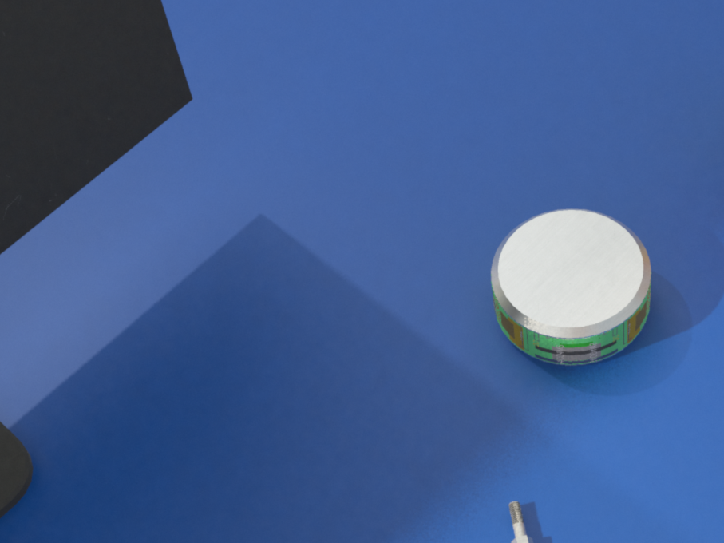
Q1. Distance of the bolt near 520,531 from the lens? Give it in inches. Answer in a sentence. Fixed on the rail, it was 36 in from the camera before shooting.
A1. The camera sees the bolt near 520,531 at a depth of 36 in.

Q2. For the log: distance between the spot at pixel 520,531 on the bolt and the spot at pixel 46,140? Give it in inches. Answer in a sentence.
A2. The straight-line distance between the spot at pixel 520,531 on the bolt and the spot at pixel 46,140 is 14 in.

